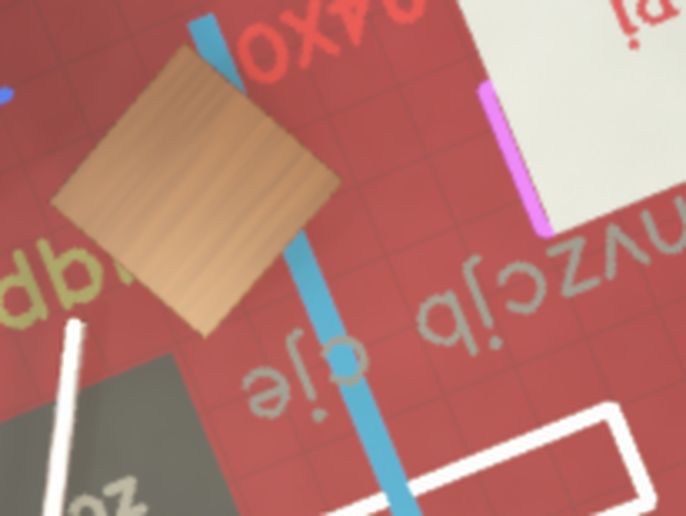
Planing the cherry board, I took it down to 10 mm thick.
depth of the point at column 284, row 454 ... 192 mm
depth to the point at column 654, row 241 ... 194 mm
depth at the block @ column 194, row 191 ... 158 mm
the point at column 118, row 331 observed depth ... 190 mm
